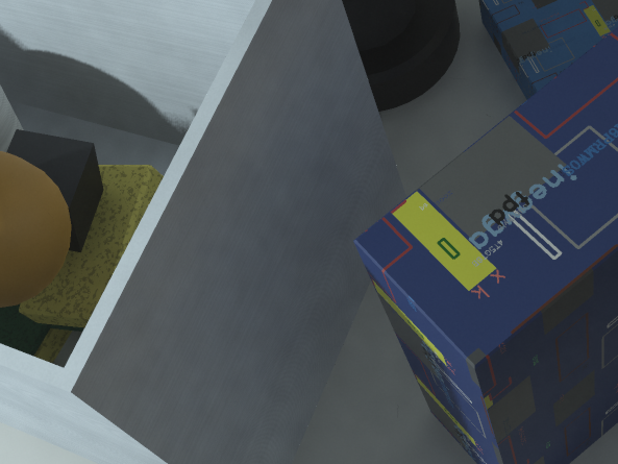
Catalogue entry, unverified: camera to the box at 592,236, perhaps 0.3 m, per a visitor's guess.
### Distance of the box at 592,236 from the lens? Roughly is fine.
0.34 m.

